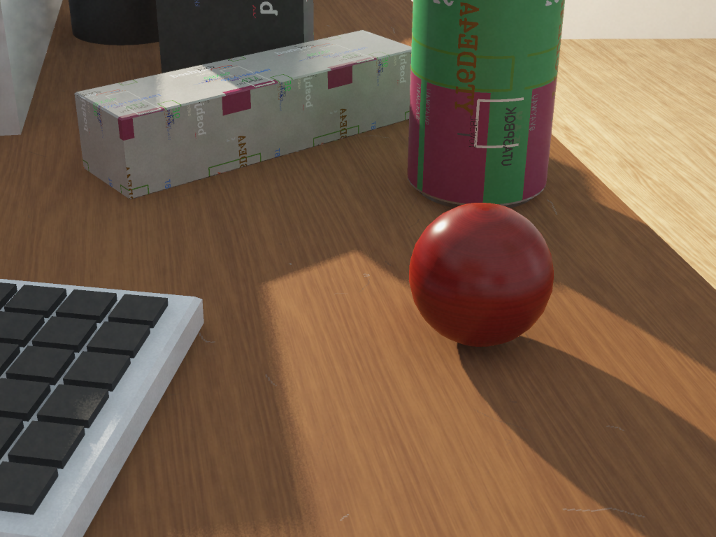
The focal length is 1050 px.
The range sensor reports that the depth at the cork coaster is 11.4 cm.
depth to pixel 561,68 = 329.4 cm.
